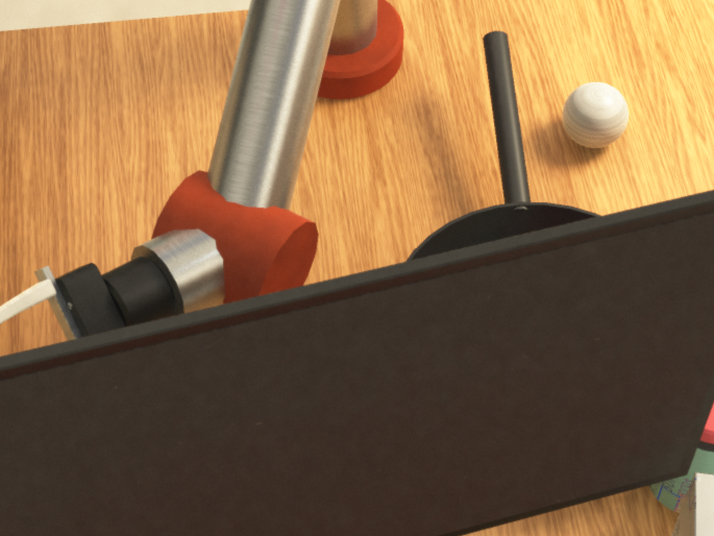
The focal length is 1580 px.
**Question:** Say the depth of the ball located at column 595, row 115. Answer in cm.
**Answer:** Looks like 132.9 cm.

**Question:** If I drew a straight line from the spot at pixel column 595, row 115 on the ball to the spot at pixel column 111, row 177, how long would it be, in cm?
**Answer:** I get 41.6 cm.

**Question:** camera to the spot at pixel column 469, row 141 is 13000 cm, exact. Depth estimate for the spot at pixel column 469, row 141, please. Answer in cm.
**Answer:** About 137.6 cm, going by the photo. Is 13000 cm a typo?

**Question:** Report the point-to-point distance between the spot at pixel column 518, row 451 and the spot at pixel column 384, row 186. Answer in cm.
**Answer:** It's about 42.7 cm.

